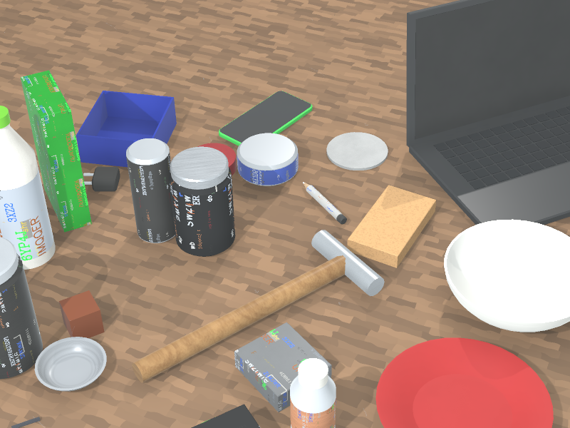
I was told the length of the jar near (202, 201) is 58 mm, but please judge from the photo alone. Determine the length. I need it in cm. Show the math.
Depth ≈ 124.3 cm
Endpoints: (197, 147), (206, 256)
Apparent size = √((206 - 197)² + (256 - 147)²) = 109 px
Focal length ≈ 1000 px
Physical size = depth × apparent size / focal length = 124.3 × 109 / 1000 = 13.5 cm
